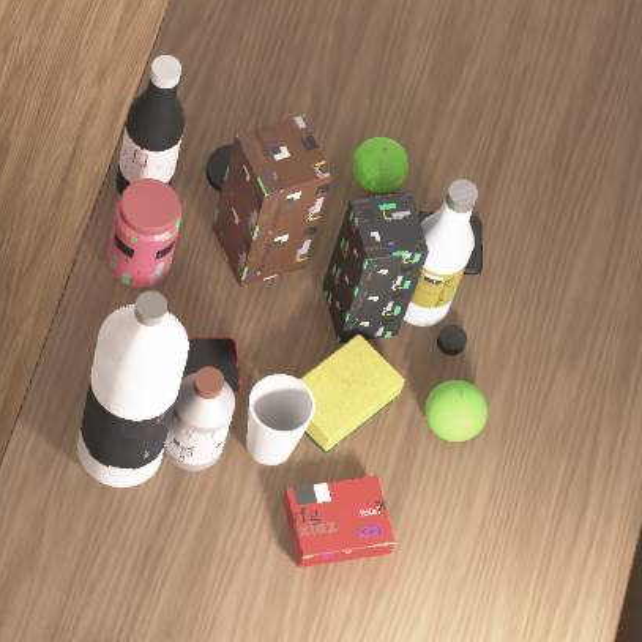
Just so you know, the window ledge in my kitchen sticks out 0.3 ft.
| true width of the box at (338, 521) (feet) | 0.3 |
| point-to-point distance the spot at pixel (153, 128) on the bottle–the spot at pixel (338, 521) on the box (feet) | 1.5 |
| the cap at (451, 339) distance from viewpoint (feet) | 10.3 |
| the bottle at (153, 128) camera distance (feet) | 10.1 |
